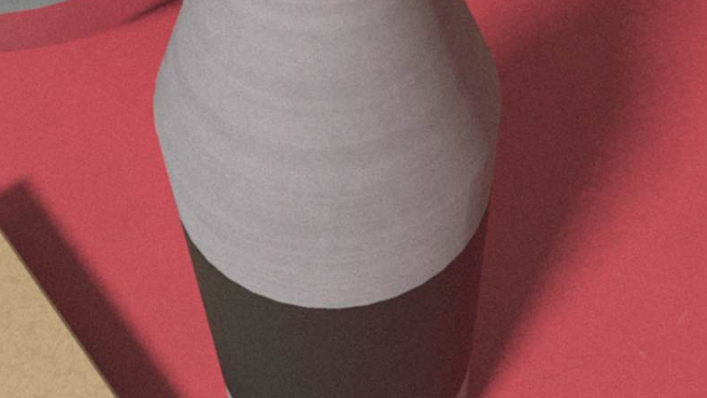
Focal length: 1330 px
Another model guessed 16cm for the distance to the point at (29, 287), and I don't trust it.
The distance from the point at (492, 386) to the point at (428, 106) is 16cm.
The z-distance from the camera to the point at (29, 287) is 34.5cm.
